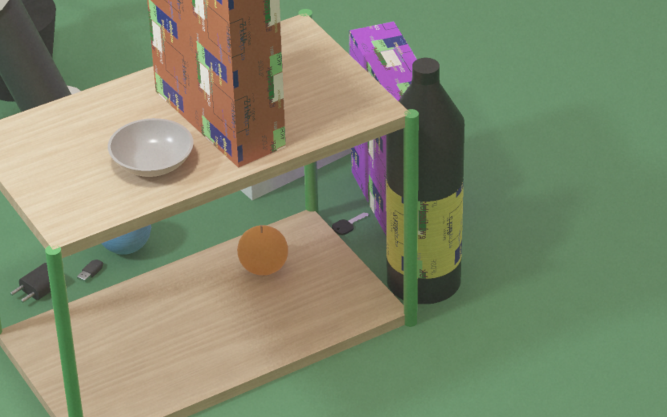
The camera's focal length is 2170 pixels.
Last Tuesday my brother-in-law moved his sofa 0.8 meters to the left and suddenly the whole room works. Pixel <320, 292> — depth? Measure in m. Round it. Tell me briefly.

2.5 meters, roughly.

